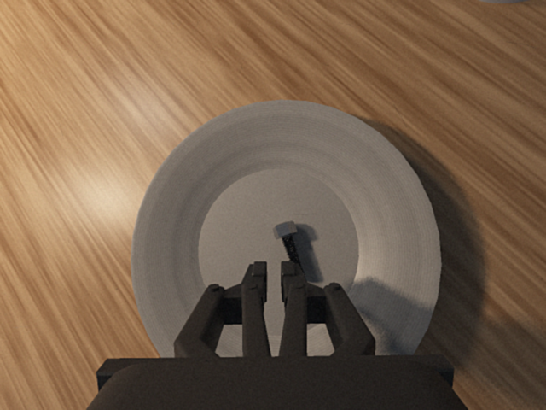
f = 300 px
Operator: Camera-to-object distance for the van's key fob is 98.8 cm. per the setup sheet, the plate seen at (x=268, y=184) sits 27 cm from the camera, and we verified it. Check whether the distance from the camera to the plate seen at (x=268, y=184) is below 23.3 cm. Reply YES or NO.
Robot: NO
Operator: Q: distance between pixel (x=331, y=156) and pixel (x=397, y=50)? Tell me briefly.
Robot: Straight line: 11.5 cm.
